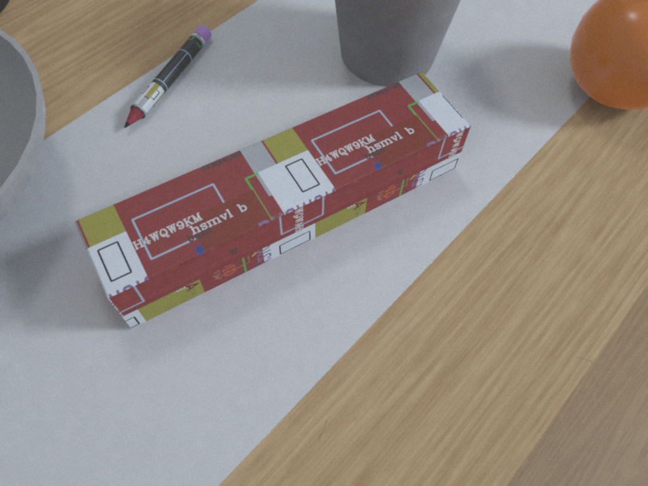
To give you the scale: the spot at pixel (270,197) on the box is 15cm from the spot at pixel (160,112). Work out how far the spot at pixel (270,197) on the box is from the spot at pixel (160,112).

From the spot at pixel (270,197) on the box to the spot at pixel (160,112) it is 15cm.

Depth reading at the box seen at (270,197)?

The distance between the lens and the box seen at (270,197) is 33.8cm.

